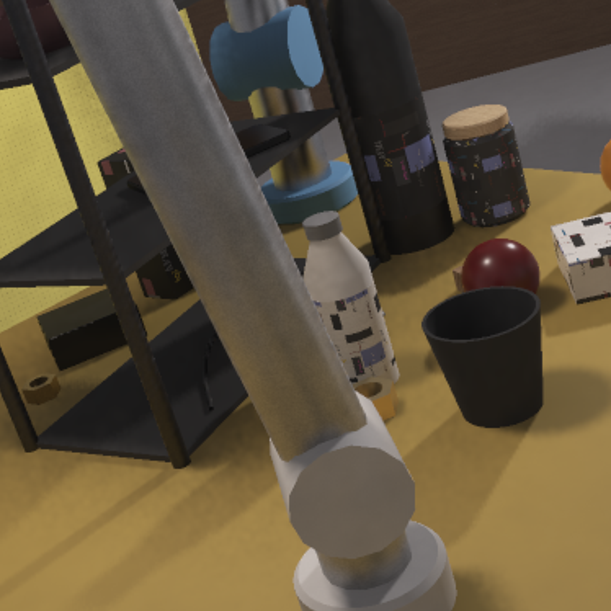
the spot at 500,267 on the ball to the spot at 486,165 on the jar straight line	8.9 inches
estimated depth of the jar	46 inches
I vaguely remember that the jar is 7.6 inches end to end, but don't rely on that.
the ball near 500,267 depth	38.3 inches
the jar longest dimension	4.8 inches
